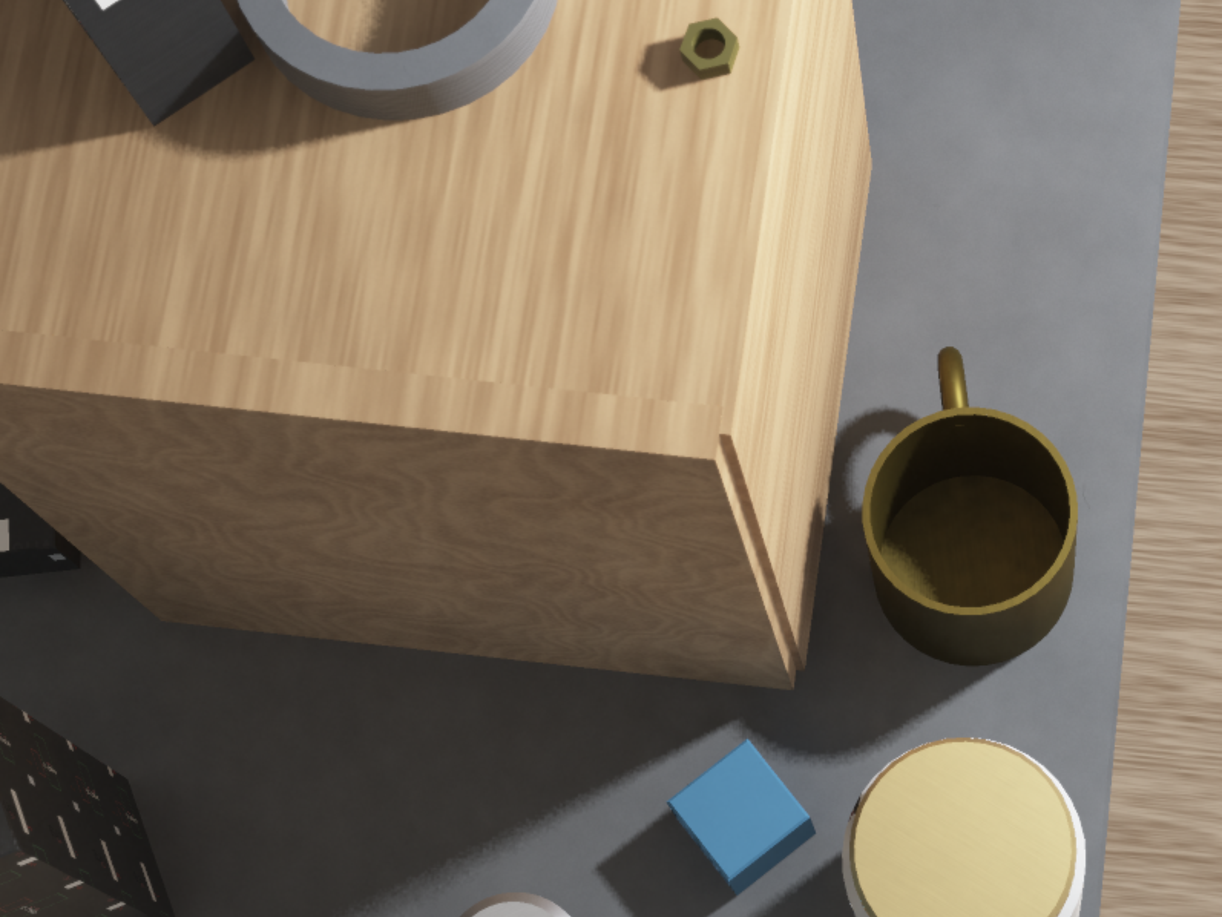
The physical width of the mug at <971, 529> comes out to 0.089 metres.
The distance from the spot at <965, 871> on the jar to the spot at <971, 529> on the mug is 0.197 metres.
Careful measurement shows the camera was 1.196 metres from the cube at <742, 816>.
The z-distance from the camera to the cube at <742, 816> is 1.196 metres.
